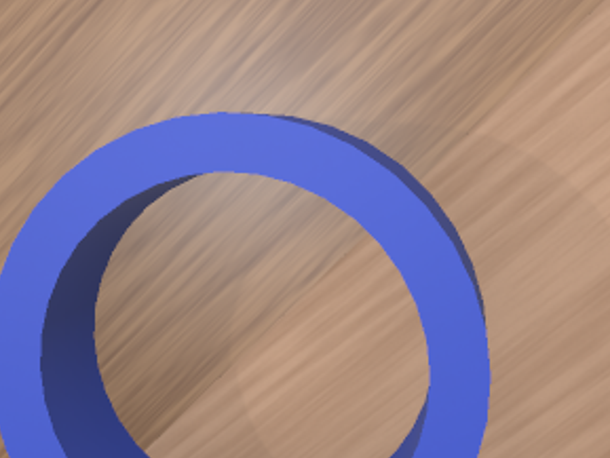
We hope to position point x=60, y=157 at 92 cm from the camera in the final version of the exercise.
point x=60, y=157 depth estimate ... 18.8 cm
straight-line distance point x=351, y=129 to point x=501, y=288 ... 4.6 cm
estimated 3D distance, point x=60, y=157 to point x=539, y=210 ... 10.5 cm
